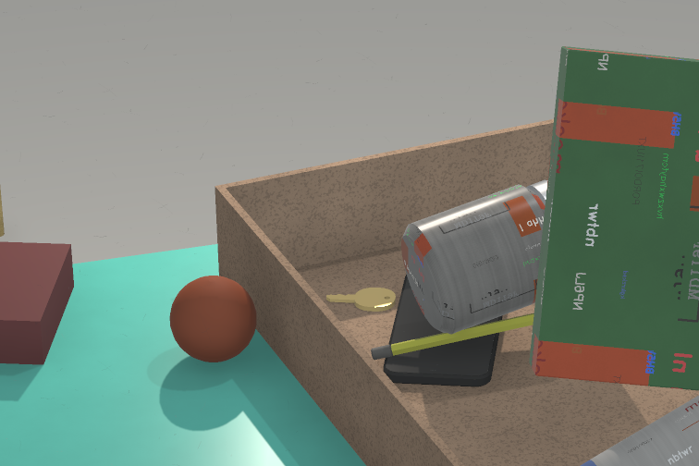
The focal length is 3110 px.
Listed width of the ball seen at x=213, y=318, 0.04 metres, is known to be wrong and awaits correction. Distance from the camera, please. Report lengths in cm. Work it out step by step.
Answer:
Real span ≈ 5.6 cm
Edges: (182, 349), (243, 288)
Span in pixels = sqrt((243 - 182)^2 + (349 - 288)^2) = 86 px
Depth = focal length * real span / span in pixels = 3110 * 5.6 / 86 = 202.5 cm
